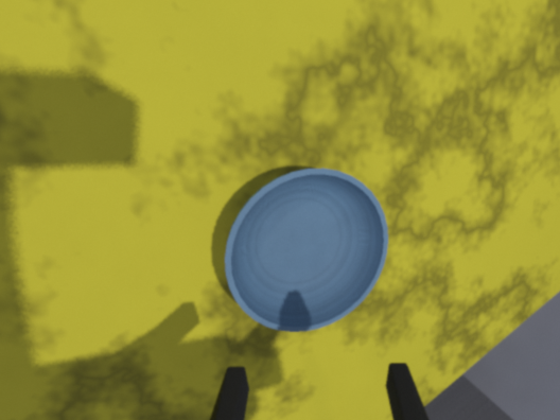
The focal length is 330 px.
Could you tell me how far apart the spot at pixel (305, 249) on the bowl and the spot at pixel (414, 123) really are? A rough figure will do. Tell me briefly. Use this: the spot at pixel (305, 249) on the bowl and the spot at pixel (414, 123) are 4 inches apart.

The answer is 4 inches.

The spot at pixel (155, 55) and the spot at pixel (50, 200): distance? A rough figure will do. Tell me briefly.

3 inches

